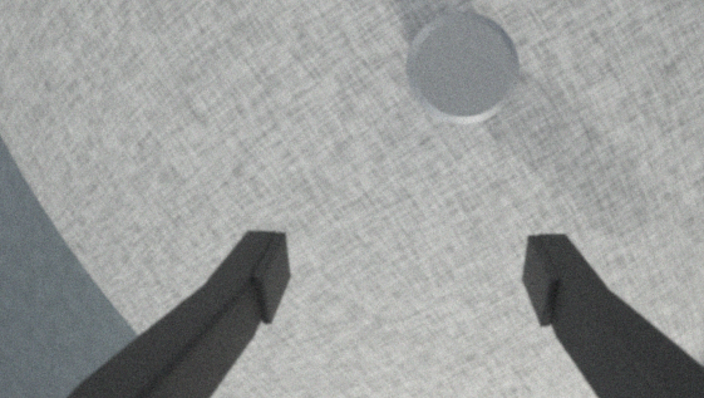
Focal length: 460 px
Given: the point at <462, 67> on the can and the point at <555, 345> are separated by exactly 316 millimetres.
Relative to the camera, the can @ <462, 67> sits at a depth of 195 millimetres.
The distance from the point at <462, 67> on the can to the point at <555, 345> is 316 millimetres.
